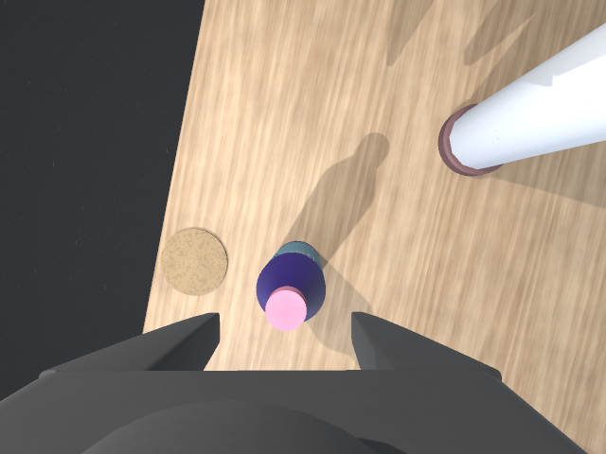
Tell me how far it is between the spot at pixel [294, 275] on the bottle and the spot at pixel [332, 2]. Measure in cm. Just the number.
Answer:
37.1
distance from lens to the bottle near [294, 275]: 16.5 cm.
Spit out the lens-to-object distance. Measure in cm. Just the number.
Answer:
16.5
